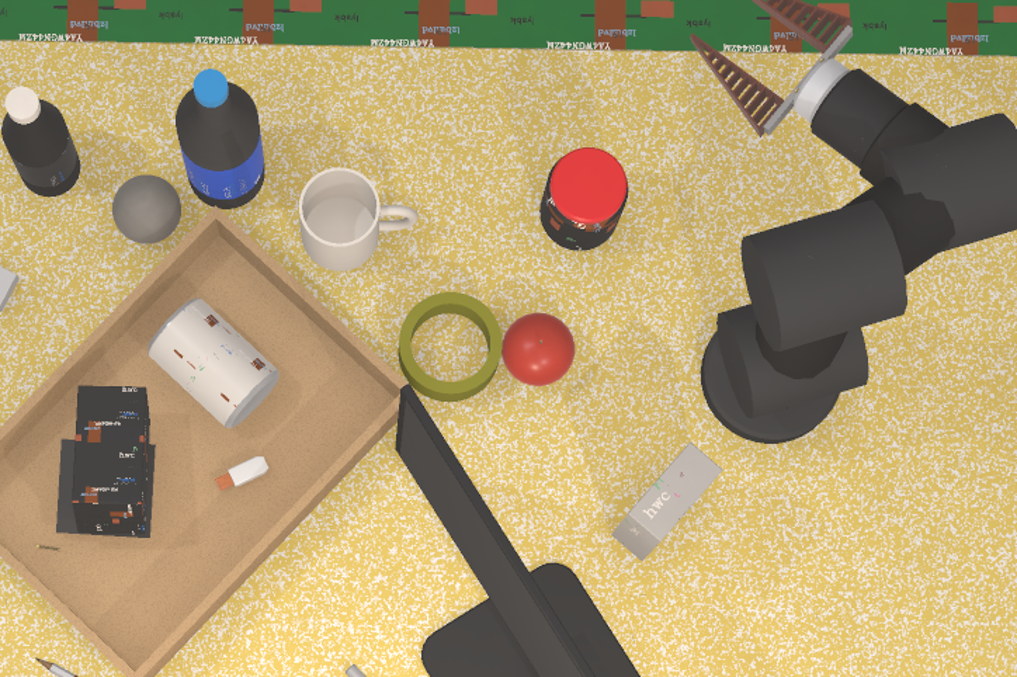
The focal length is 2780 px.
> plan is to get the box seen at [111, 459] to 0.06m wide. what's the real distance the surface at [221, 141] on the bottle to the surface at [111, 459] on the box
Somewhere around 0.31m.
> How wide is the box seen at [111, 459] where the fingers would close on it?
Approximately 0.07m.
